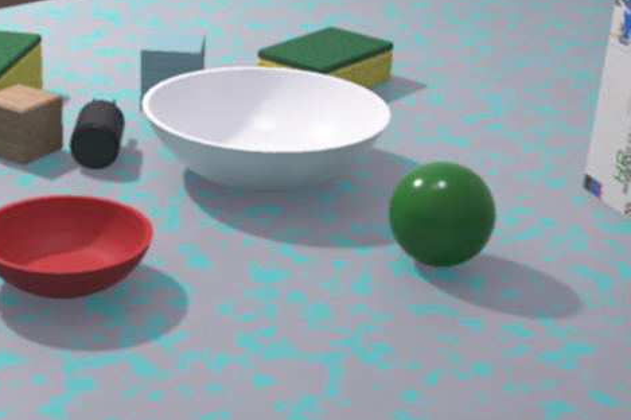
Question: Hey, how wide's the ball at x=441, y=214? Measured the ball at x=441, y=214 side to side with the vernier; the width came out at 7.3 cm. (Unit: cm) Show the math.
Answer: Real size = 7.3 cm (given)
There's nothing to calculate: the width is 7.3 cm.
